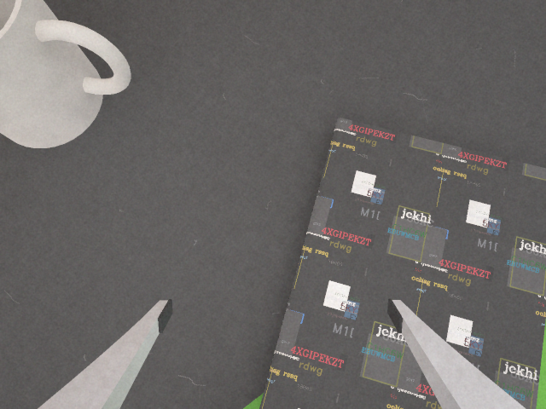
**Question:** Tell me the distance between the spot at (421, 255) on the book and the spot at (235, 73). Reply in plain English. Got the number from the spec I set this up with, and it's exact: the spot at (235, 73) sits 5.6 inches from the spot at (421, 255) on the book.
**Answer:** I get 5.6 inches.

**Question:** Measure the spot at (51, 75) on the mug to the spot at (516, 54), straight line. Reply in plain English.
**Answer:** It comes to 9.8 inches.

